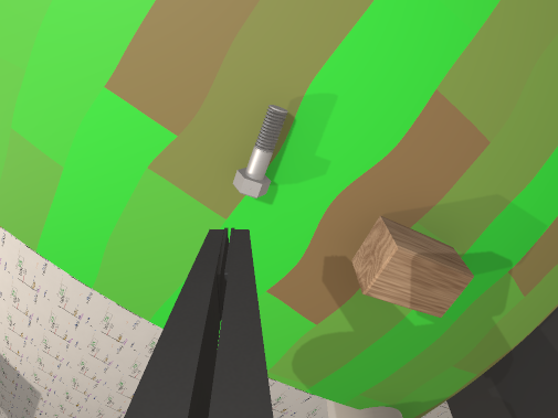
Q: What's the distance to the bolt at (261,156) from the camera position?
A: Around 7.8 inches
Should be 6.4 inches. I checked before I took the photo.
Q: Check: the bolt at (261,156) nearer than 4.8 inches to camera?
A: No
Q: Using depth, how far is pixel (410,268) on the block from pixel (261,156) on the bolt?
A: Around 3.7 inches
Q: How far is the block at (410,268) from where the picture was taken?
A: Around 6.6 inches
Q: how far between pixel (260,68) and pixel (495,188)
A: Around 6 inches
